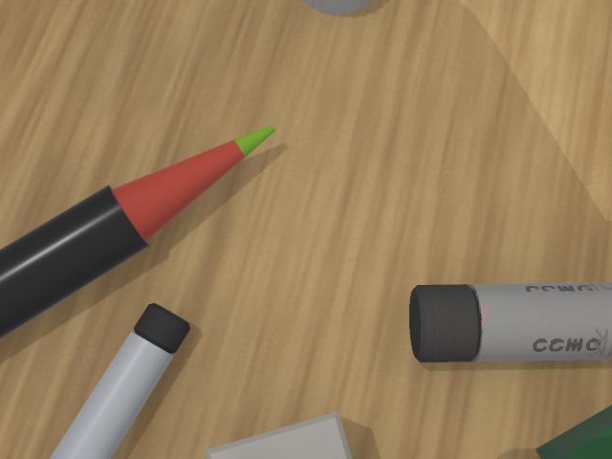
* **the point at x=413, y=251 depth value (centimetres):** 16.8
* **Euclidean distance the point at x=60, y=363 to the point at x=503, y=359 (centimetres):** 11
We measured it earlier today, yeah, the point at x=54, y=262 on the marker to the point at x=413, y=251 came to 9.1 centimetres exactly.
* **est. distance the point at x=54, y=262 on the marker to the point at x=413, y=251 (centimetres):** 9.1
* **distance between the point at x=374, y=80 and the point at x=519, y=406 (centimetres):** 9.8
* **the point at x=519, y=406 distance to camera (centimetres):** 15.6
